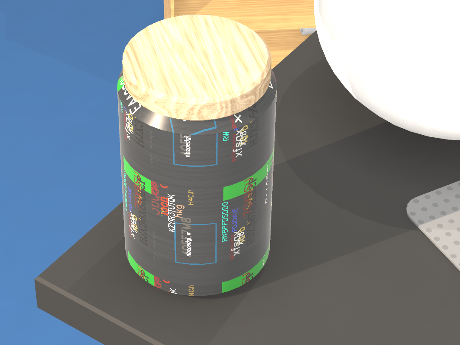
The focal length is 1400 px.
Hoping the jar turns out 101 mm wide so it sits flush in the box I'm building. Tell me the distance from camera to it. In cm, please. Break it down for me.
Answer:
Physical size ≈ 8.6 cm
Endpoints: (120, 155), (273, 155)
Size in pixels = 273 − 120 = 153 px
Distance = focal length × physical size / size in pixels = 1400 × 8.6 / 153 = 78.7 cm
